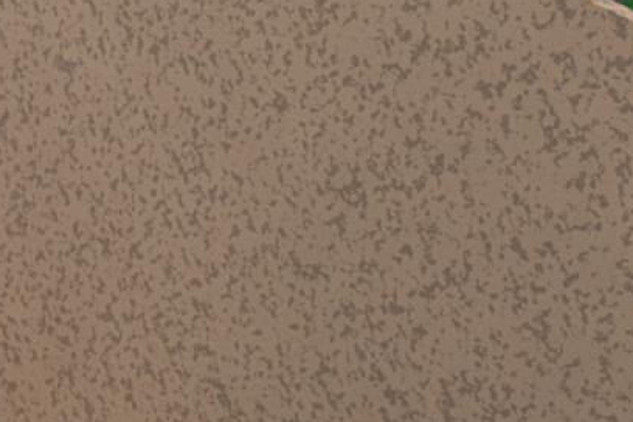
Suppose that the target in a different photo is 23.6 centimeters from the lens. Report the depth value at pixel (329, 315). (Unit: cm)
56.2
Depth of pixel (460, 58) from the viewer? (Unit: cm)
51.6
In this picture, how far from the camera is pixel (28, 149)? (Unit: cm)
63.2
